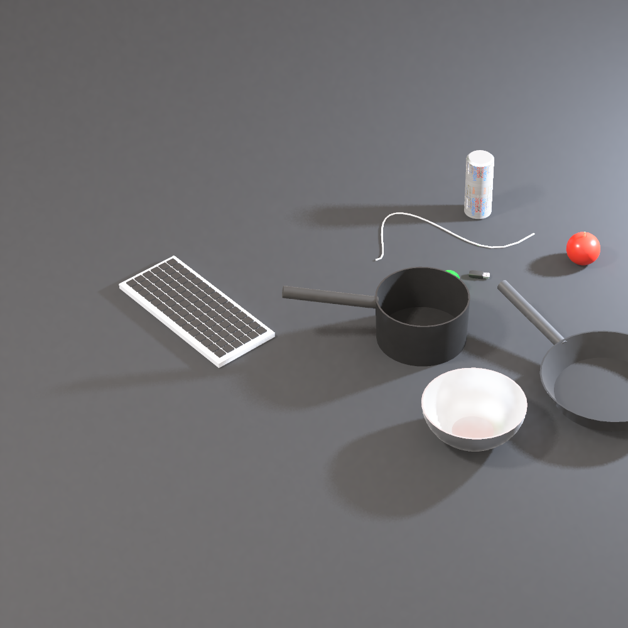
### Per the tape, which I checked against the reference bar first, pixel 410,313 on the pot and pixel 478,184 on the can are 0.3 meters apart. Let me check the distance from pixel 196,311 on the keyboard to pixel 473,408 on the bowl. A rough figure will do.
0.5 meters

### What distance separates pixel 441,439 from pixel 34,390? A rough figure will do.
0.7 meters

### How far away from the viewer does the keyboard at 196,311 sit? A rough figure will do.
3.4 meters

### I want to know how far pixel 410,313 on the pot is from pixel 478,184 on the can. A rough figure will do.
0.3 meters

